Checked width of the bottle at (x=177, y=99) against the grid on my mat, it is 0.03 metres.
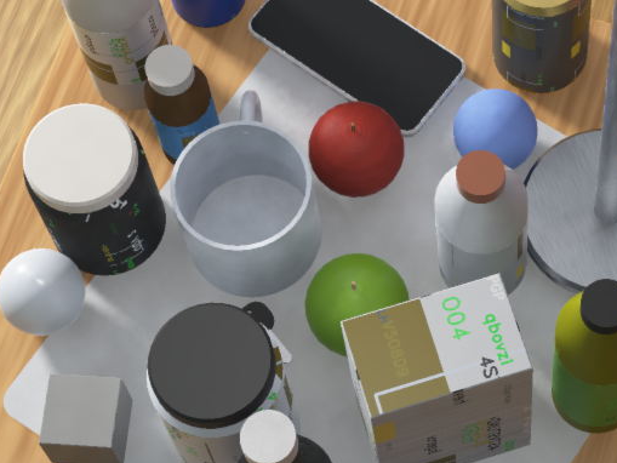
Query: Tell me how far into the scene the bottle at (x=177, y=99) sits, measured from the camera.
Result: Approximately 1.01 metres
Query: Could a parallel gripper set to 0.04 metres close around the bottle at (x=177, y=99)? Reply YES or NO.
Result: YES
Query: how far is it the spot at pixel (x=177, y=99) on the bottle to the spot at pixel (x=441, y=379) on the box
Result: Approximately 0.2 metres
